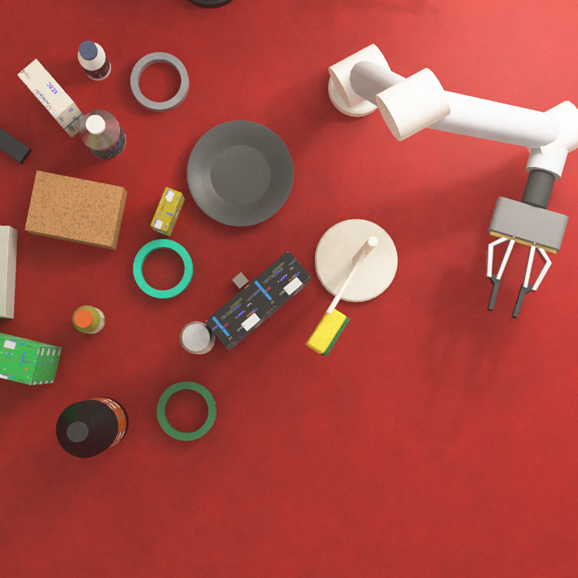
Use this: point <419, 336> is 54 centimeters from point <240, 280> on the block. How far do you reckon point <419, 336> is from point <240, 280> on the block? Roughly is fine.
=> 54 centimeters
